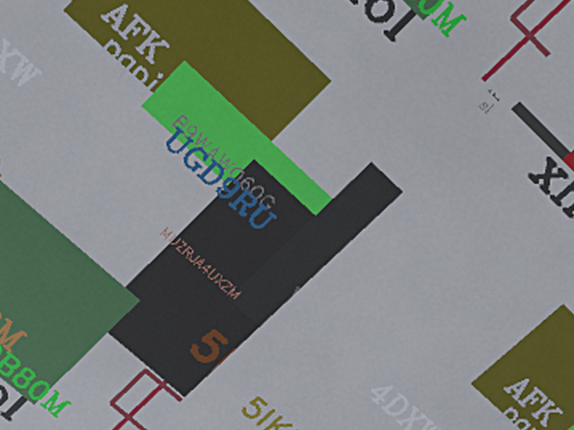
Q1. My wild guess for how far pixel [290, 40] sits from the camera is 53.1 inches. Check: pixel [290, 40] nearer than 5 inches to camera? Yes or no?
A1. No

